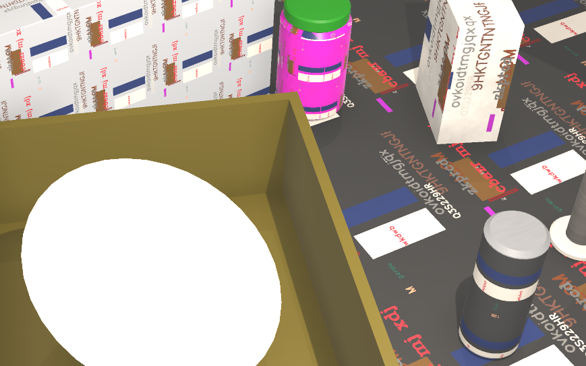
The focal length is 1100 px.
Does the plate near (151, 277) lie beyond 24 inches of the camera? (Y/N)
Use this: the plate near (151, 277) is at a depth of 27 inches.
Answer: Y
